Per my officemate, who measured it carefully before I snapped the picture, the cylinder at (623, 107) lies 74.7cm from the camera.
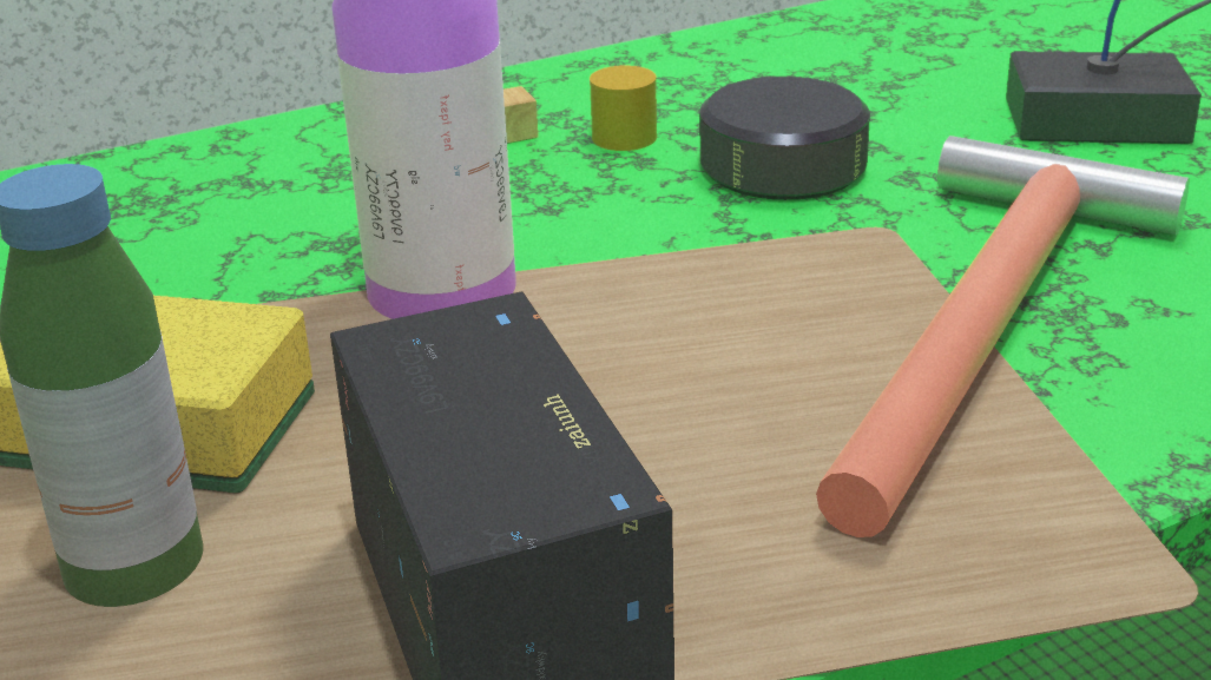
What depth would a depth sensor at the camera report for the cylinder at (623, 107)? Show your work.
Depth ≈ 74.7 cm, as given
No estimate is needed, so the answer is 74.7 cm.
